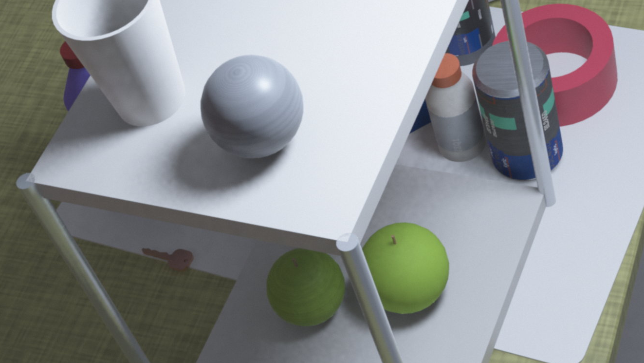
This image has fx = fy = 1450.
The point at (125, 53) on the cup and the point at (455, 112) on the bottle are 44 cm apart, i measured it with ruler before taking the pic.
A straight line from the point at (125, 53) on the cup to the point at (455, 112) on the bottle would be 44 cm long.
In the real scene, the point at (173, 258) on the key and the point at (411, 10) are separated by 44.5 cm, point to point.
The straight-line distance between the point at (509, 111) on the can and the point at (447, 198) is 10.9 cm.
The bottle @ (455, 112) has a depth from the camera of 129.7 cm.
